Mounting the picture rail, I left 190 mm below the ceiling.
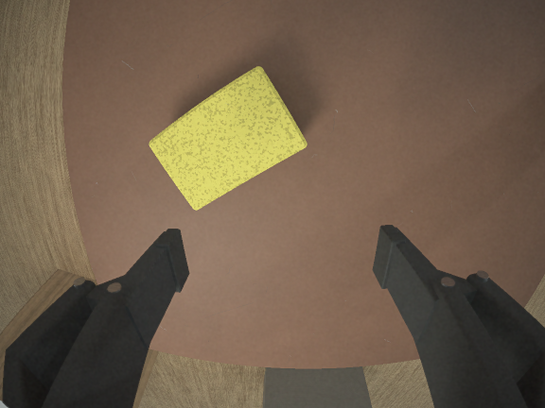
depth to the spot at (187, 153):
161 mm.
